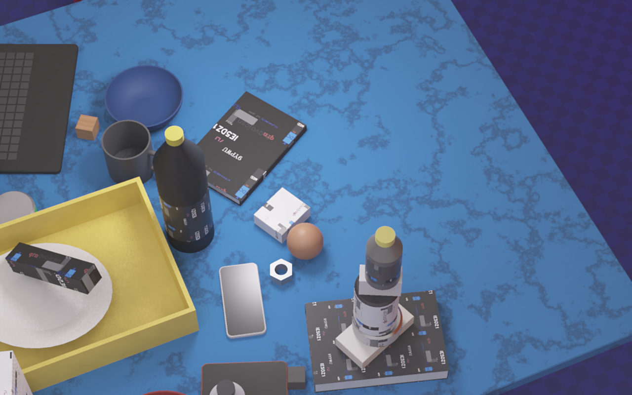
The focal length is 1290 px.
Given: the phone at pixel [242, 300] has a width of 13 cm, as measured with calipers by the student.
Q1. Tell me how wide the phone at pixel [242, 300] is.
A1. 13 cm

